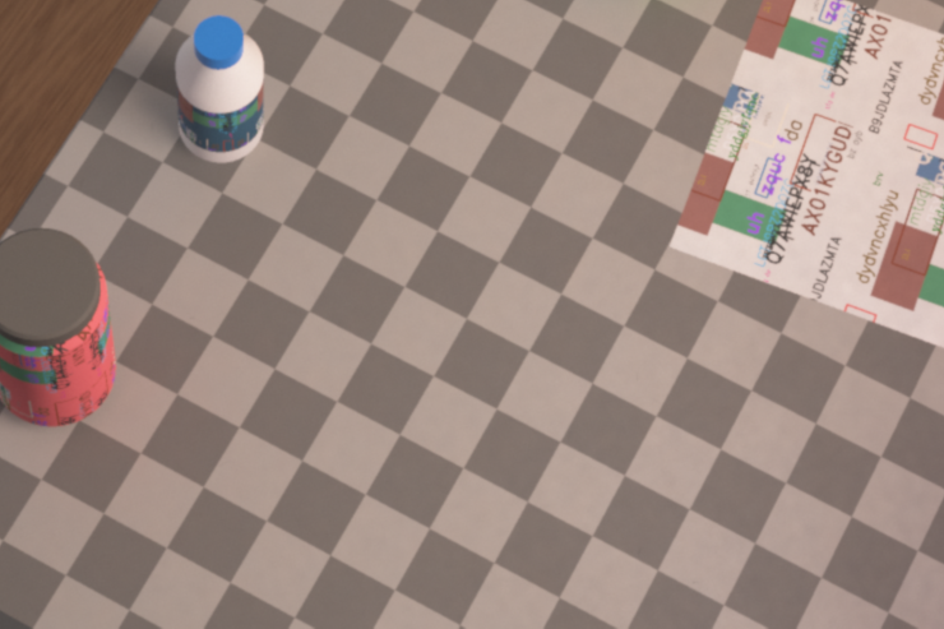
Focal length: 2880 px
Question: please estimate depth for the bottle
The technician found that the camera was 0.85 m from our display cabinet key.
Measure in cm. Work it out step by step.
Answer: Actual span ≈ 5.2 cm
Edge pixels: (176, 88), (263, 88)
Apparent span = 263 − 176 = 87 px
Distance from the camera = focal length × actual span ÷ apparent span = 2880 × 5.2 ÷ 87 = 172.1 cm
